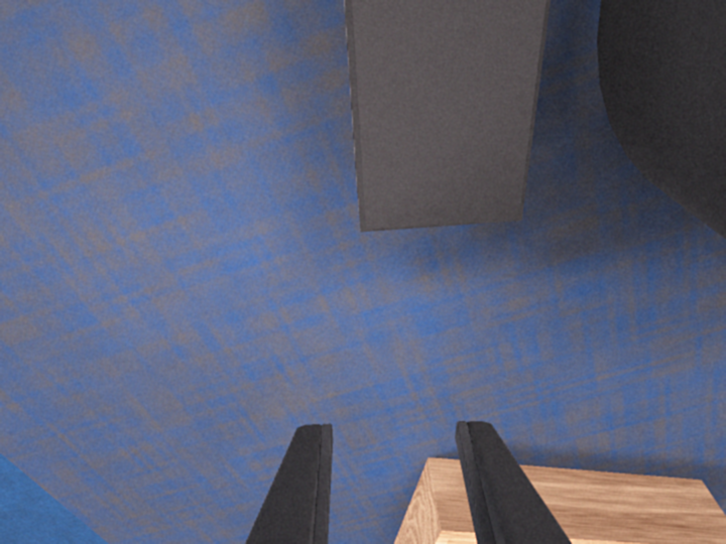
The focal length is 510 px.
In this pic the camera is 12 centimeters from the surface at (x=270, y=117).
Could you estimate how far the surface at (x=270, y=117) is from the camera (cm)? 12 centimeters.
